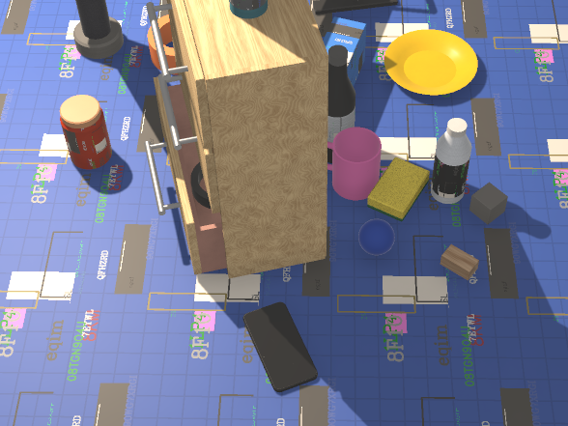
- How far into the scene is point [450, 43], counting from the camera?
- 1.96 metres
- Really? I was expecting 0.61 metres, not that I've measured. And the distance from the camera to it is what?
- 1.96 metres
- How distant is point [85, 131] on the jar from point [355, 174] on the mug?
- 0.44 metres
